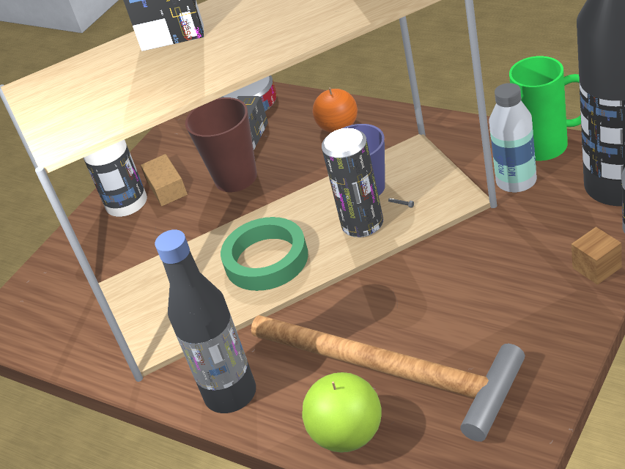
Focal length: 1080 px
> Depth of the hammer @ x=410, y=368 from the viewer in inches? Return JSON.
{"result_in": 44.7}
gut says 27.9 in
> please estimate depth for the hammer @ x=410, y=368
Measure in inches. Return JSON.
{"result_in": 44.7}
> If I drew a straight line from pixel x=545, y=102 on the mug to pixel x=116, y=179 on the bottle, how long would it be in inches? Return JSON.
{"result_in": 22}
